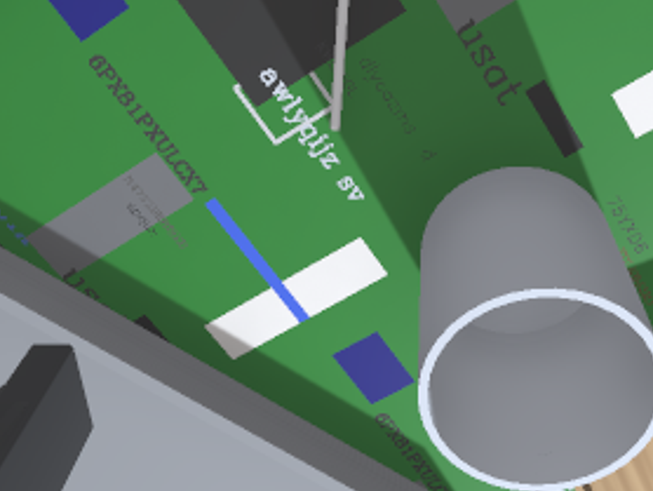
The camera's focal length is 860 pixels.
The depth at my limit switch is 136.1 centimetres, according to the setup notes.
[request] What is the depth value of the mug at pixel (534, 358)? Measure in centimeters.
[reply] ~34.3 centimetres.
